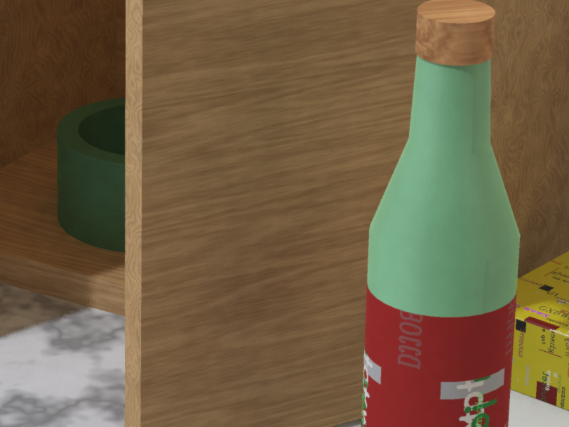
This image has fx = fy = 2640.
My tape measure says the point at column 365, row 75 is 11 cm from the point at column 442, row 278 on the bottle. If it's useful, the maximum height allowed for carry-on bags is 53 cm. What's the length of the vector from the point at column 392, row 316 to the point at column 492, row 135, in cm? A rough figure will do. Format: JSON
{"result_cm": 17}
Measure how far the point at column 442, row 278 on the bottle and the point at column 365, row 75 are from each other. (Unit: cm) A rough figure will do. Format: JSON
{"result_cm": 11}
